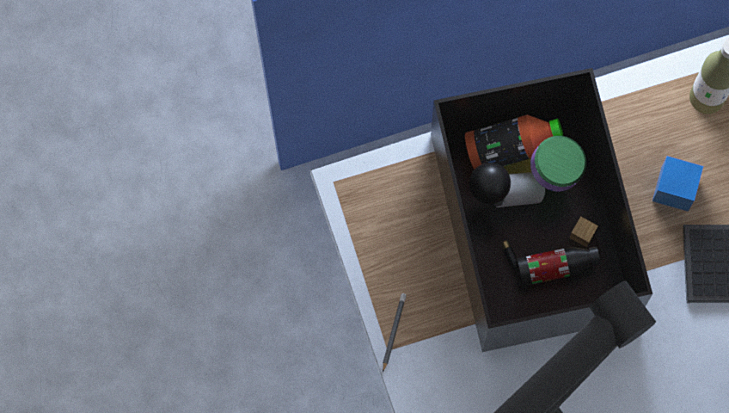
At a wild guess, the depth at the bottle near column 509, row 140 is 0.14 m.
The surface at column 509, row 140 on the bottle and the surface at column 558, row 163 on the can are 0.09 m apart.
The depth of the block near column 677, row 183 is 2.97 m.
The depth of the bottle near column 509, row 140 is 2.94 m.
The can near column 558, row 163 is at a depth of 2.9 m.
